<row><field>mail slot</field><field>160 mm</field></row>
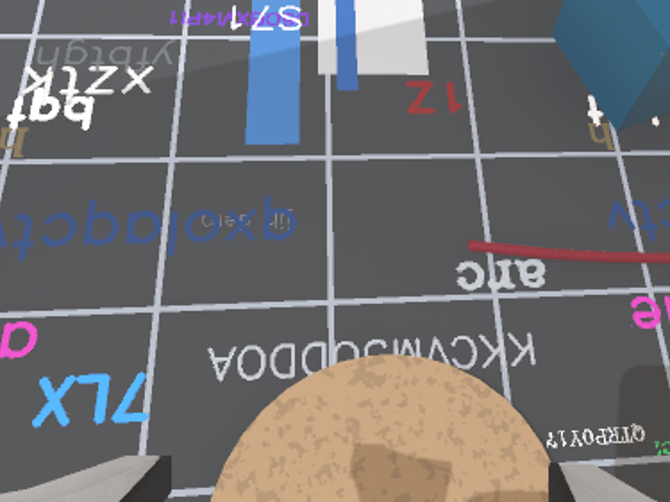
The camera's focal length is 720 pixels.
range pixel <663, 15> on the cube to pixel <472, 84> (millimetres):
74
